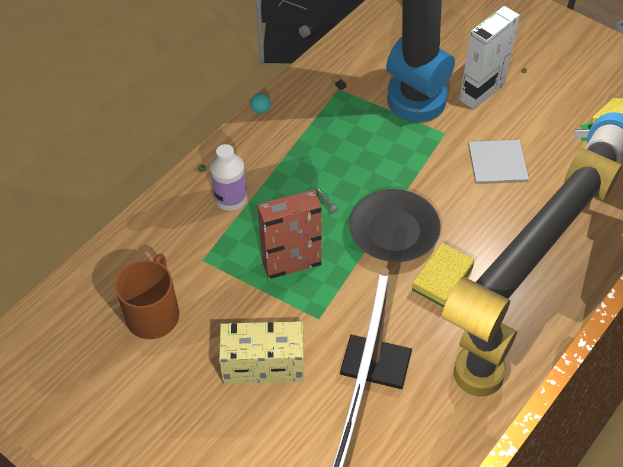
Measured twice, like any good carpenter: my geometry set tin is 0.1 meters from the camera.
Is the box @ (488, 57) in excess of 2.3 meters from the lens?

no

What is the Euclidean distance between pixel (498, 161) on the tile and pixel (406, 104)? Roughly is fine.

around 0.2 meters

